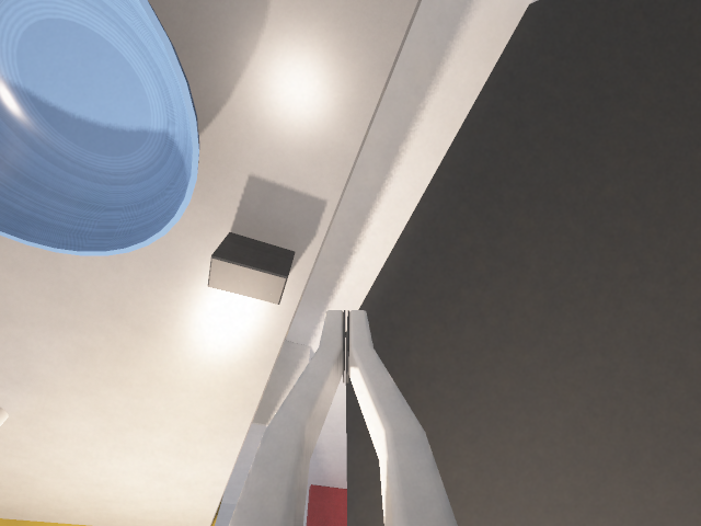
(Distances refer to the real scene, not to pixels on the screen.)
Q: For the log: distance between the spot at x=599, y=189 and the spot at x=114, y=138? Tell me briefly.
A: My estimate is 53.7 centimeters.
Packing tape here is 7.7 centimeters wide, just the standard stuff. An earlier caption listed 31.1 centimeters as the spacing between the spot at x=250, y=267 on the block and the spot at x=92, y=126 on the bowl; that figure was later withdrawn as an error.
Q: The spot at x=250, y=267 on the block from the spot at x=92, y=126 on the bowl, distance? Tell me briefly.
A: It's about 12.7 centimeters.
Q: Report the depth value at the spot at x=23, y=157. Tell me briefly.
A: 16.6 centimeters, roughly.
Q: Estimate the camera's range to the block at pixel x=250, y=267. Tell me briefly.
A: About 18.8 centimeters from the camera.
